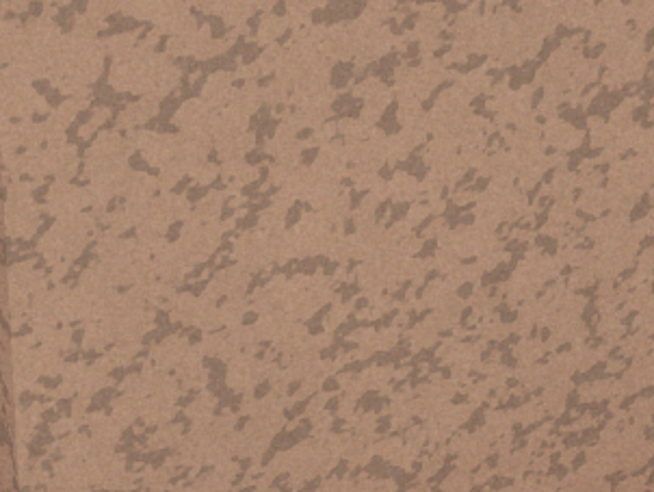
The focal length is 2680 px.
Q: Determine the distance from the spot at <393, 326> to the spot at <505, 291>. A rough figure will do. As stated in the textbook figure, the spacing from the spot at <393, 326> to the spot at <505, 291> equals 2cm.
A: 2cm
